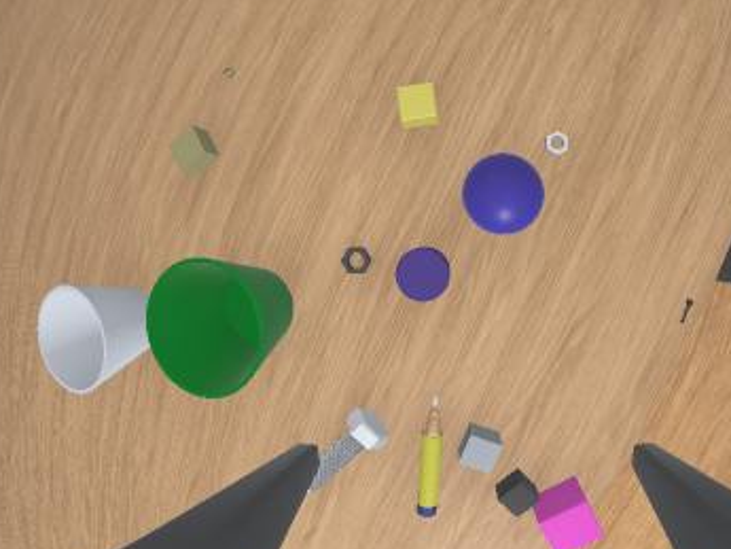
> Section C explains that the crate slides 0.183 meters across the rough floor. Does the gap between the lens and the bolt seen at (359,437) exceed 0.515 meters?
No.
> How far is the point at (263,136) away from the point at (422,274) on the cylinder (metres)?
Somewhere around 0.171 meters.
